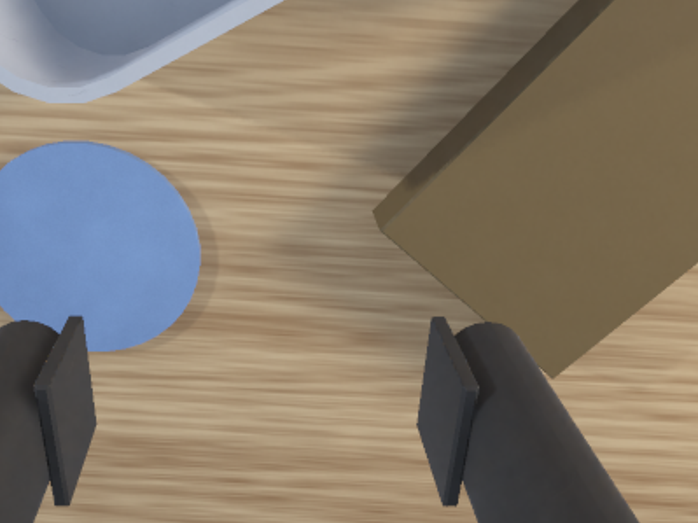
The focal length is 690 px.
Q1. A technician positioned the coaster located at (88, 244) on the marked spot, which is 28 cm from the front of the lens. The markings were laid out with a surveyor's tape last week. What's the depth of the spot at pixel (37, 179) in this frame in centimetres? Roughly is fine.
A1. The distance between the lens and the spot at pixel (37, 179) is 27 cm.

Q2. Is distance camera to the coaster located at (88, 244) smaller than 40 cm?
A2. Yes.

